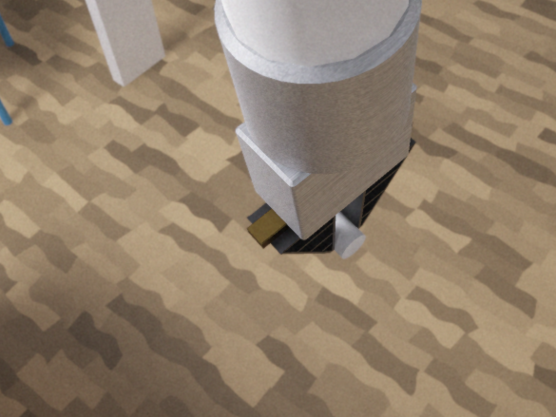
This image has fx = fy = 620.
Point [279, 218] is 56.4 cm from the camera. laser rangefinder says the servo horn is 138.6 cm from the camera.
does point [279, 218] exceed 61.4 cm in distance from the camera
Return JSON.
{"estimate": false}

